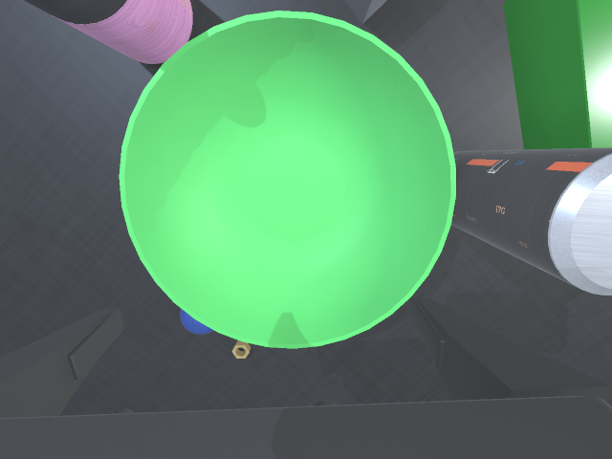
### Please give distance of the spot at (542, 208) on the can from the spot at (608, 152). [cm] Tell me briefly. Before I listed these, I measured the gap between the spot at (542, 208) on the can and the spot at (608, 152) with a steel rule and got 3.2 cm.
Based on your figure, 3.2 cm.

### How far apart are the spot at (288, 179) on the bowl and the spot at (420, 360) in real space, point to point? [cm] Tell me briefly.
I get 23.7 cm.

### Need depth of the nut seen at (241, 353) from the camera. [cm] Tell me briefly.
32.9 cm.

